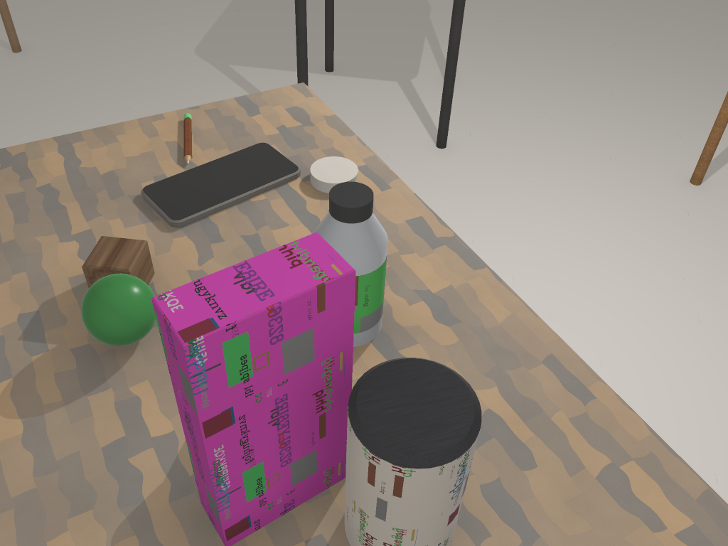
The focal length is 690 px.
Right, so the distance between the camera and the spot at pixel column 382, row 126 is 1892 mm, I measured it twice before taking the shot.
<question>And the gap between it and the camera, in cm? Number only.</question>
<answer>189.2</answer>
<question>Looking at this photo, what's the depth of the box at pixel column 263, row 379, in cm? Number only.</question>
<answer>32.1</answer>
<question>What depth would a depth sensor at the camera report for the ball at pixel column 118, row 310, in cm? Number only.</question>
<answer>47.1</answer>
